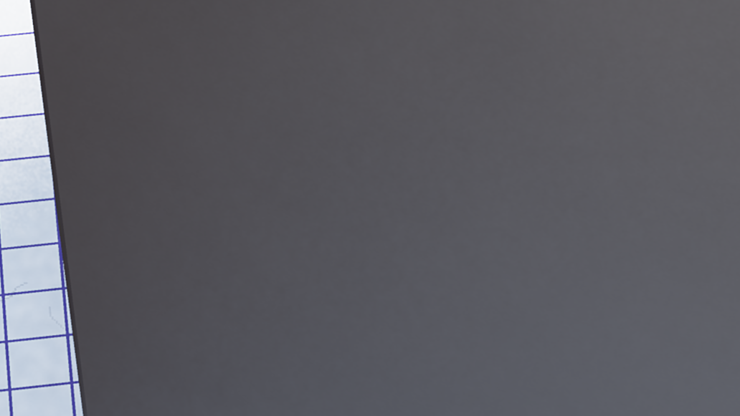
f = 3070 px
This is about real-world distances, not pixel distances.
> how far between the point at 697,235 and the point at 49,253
263 millimetres.
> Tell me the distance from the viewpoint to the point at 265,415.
656 millimetres.
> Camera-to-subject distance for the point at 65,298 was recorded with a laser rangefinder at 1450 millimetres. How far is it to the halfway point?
725 millimetres.
